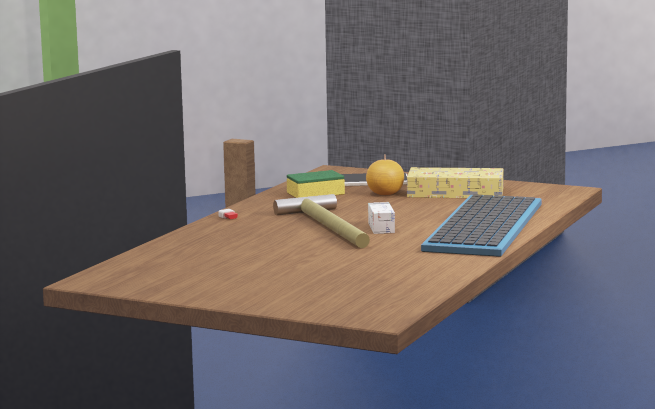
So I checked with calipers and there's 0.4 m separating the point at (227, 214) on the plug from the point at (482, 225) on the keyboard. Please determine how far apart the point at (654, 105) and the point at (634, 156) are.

0.32 m

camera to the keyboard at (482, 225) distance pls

2.35 m from the camera.

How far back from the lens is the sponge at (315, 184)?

That's 2.61 m.

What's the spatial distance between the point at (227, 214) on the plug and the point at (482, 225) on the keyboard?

It's 0.4 m.

